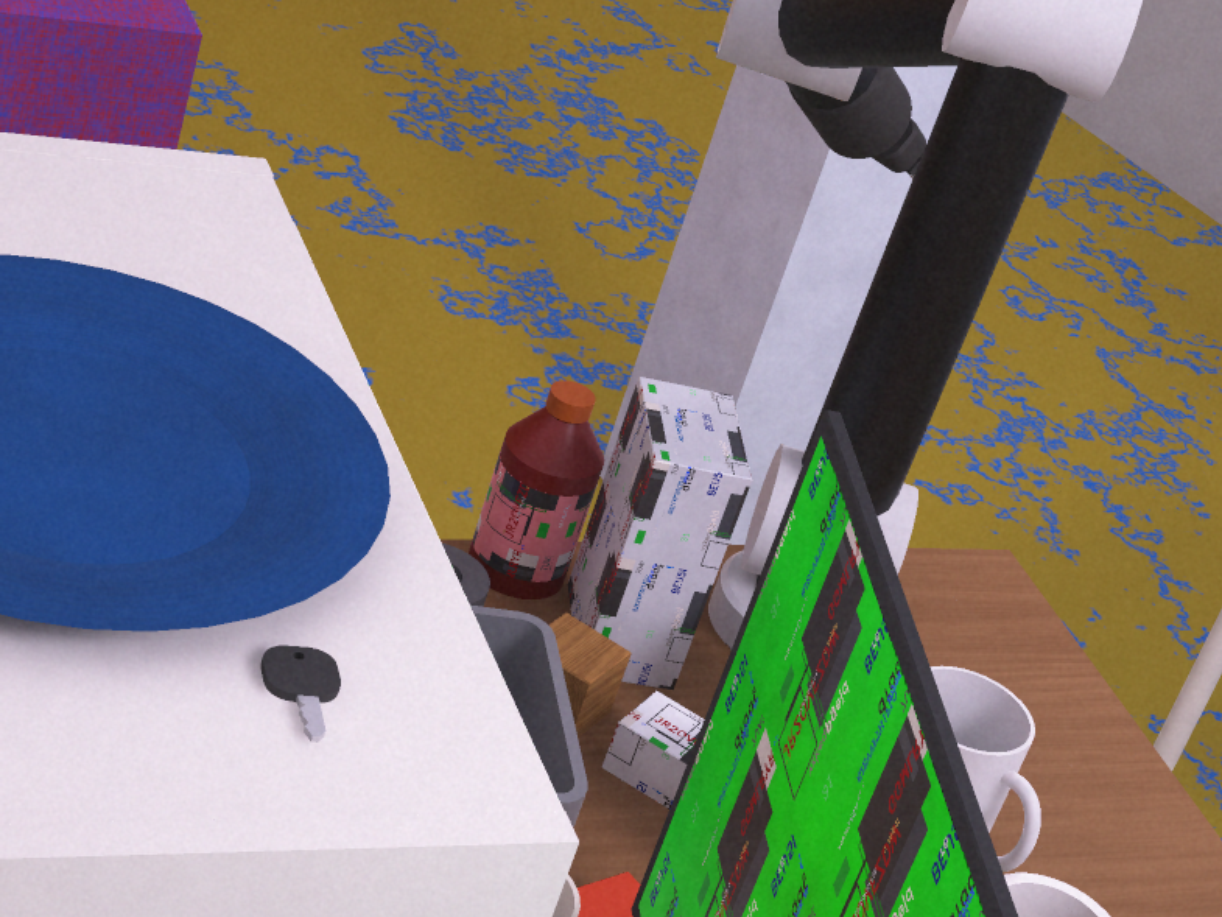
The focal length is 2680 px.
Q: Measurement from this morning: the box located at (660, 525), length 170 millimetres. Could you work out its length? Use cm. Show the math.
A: True span ≈ 17.0 cm (from the question)
There's nothing to calculate: the length is 17.0 cm.
